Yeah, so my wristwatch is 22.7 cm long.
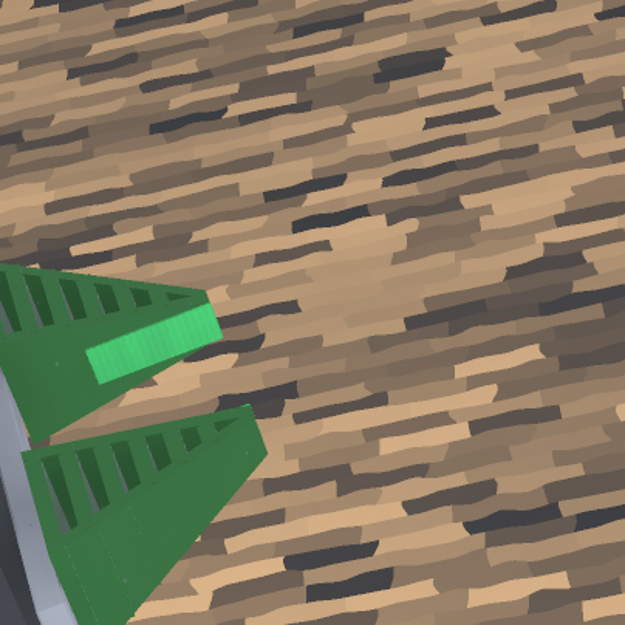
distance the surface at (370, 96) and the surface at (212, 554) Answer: As the crow flies, the surface at (370, 96) to the surface at (212, 554) is 65.7 cm.
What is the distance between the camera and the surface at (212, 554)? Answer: The depth of the surface at (212, 554) is 242.4 cm.
